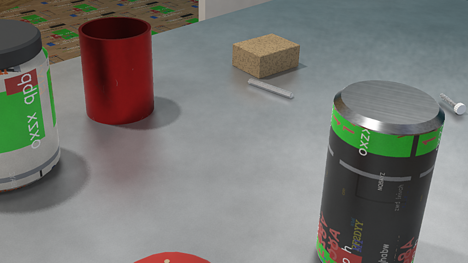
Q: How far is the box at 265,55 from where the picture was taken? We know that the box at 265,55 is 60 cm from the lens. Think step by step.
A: Distance from the camera = 60.0 cm, as given
No estimate is needed, so the answer is 60.0 cm.
